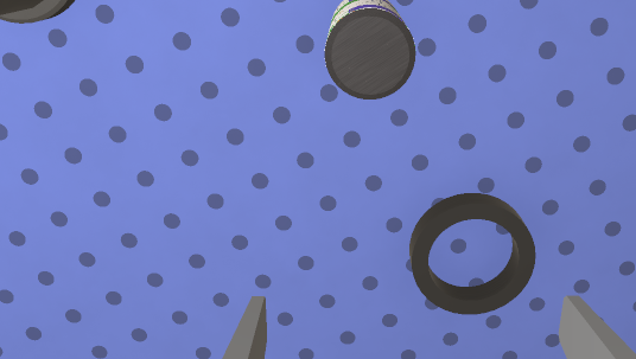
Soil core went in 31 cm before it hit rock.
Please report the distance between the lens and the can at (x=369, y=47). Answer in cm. approximately 37.6 cm
